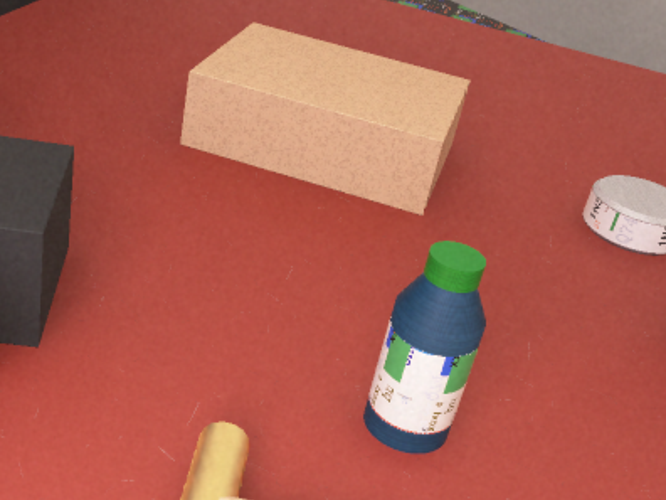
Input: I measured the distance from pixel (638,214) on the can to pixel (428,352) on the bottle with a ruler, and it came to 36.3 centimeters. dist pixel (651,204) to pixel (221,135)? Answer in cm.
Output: 36.5 centimeters.
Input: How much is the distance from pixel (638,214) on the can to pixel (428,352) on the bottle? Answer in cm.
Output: 36.3 centimeters.
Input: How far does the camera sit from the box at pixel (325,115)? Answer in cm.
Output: 77.5 centimeters.
